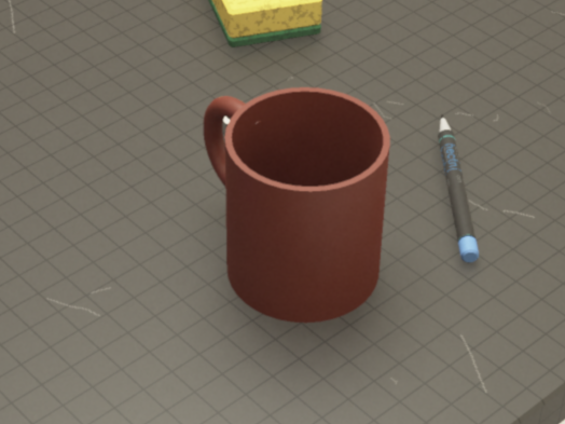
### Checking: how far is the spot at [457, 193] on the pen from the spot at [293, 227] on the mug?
0.132 m

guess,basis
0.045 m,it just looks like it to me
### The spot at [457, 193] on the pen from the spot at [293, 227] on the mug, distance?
0.132 m

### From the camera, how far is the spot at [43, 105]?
0.823 m

